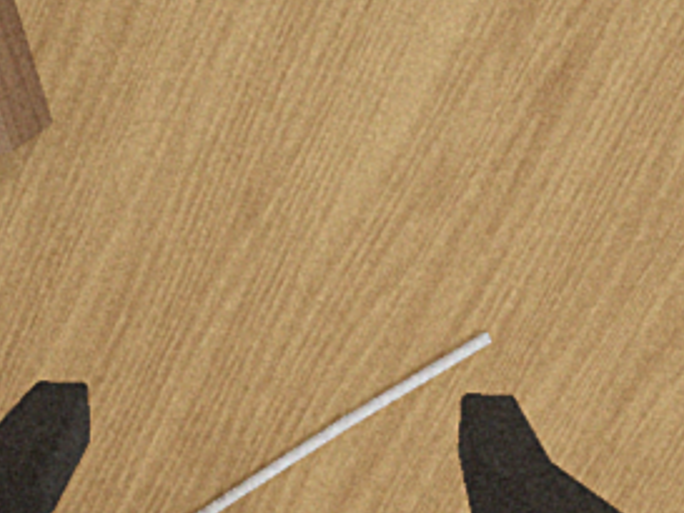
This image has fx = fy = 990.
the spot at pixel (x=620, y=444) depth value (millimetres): 439
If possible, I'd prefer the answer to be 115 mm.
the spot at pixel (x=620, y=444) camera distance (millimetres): 439
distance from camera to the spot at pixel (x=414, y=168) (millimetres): 398
